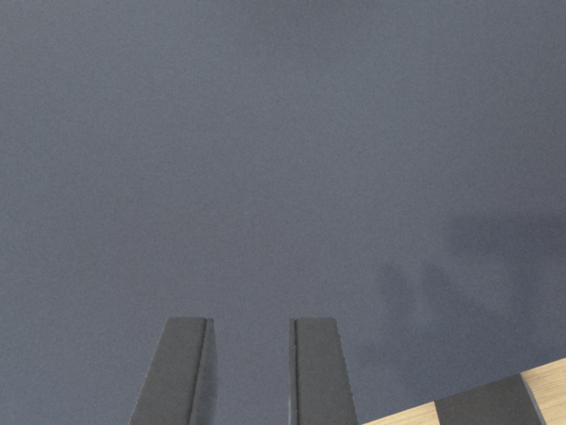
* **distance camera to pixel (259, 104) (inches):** 11.9
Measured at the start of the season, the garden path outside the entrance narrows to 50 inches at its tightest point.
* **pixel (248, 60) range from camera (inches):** 11.3
